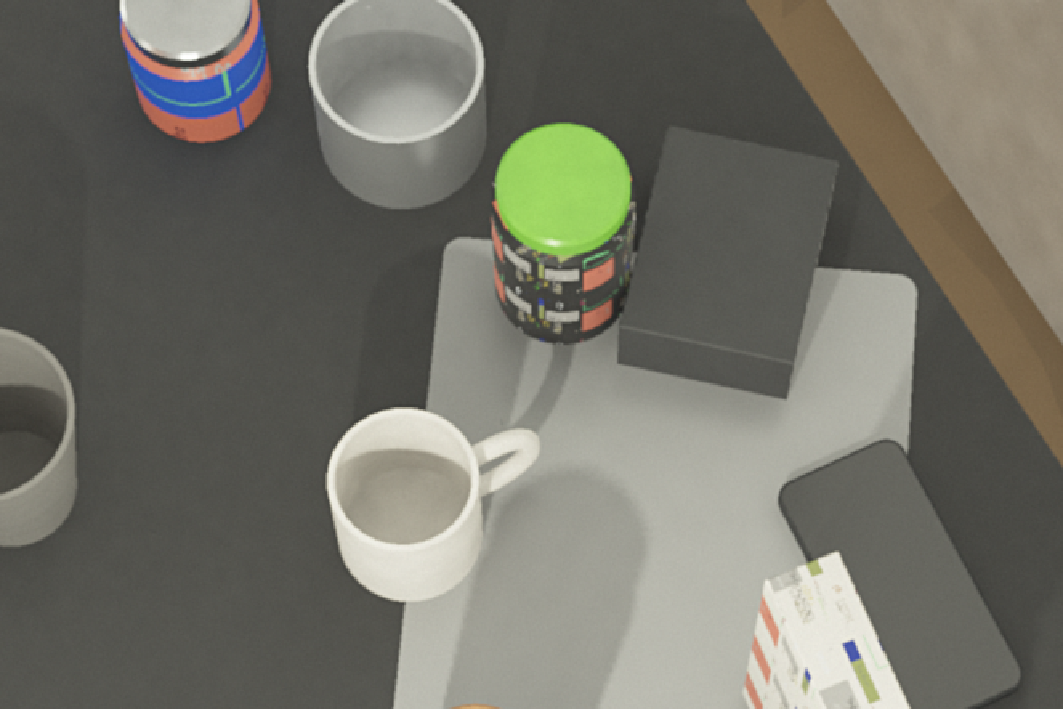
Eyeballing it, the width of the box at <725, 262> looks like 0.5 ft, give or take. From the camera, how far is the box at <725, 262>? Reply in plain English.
Approximately 5.4 ft.

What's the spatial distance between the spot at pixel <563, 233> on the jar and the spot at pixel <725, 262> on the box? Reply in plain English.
Straight line: 0.4 ft.

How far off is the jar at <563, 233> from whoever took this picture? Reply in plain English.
Somewhere near 5.1 ft.

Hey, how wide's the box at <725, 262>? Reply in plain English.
About 0.3 ft.

